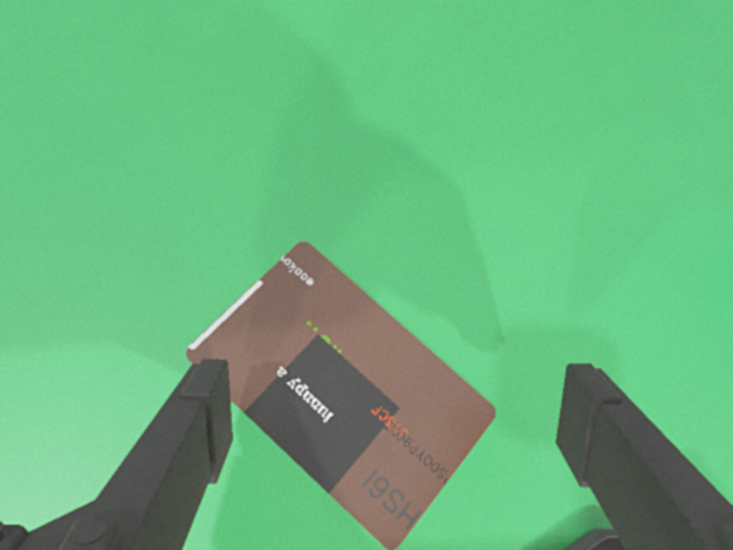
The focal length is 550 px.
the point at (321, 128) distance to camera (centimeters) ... 20.3
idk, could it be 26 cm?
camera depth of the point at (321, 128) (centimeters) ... 20.3
